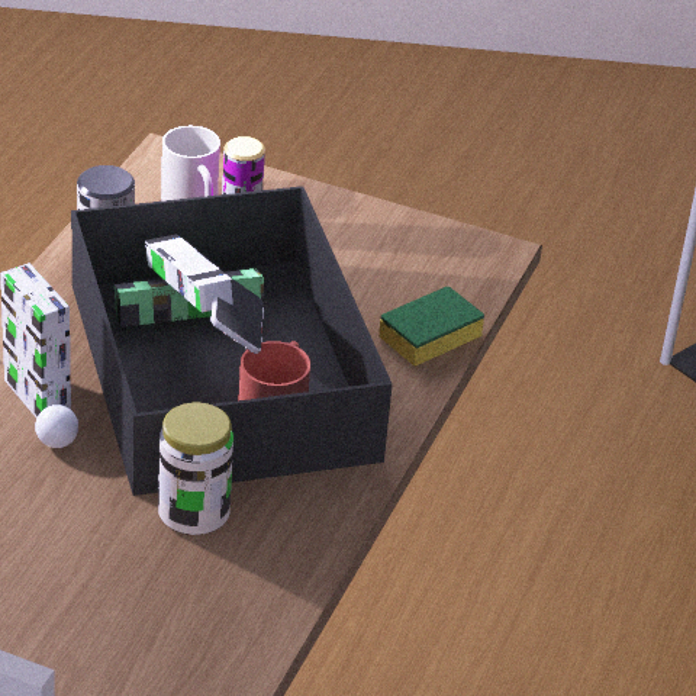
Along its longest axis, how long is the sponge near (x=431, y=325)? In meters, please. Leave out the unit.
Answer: 0.12
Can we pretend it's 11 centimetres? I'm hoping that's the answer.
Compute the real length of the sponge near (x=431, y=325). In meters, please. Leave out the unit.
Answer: 0.12
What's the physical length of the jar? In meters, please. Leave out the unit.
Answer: 0.15
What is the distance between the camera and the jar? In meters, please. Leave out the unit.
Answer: 2.39
